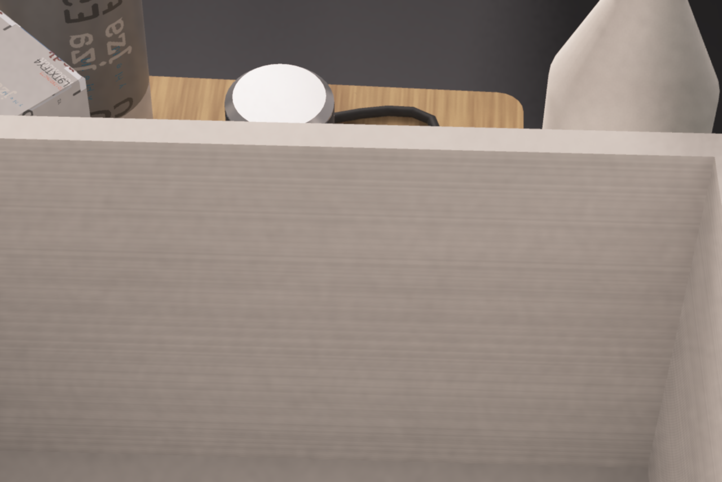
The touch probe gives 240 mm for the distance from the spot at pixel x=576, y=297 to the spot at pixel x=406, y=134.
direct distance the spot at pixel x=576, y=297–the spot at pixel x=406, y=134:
240 mm
